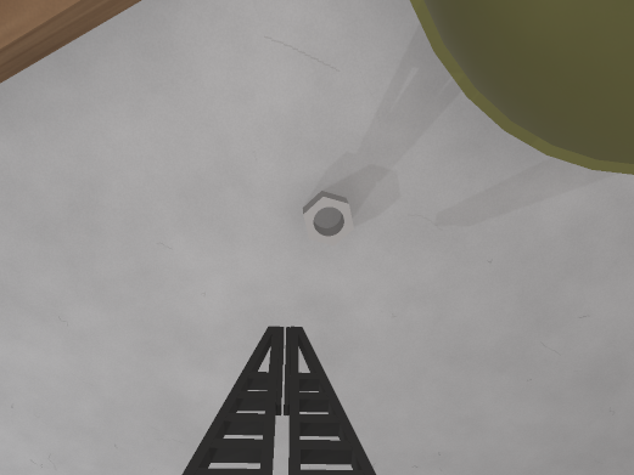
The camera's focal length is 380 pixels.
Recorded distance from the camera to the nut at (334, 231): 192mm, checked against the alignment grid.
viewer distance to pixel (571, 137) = 144mm
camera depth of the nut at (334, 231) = 192mm
